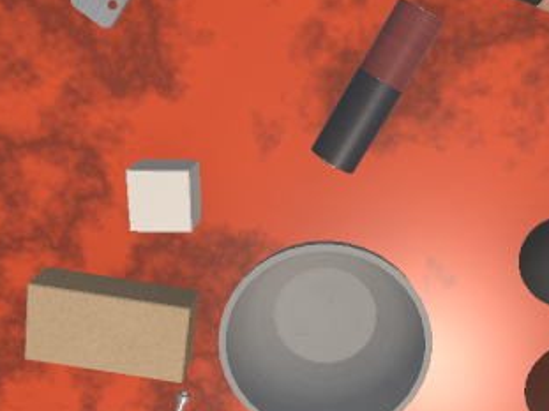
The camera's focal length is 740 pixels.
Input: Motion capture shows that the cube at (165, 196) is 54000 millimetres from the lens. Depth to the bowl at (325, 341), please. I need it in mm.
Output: 343 millimetres.
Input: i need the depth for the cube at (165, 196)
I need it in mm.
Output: That 54000 millimetres doesn't fit this picture. I'd estimate 310 millimetres.
